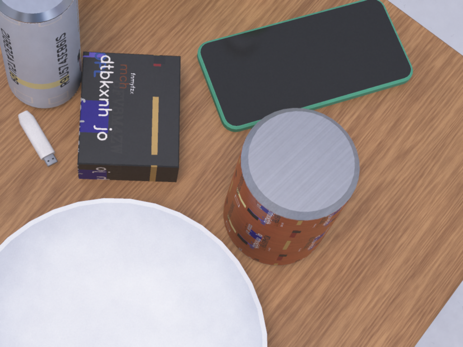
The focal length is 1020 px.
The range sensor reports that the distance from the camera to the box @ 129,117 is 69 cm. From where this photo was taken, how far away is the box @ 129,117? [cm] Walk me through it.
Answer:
Depth ≈ 69.0 cm, as given
No estimate is needed, so the answer is 69.0 cm.
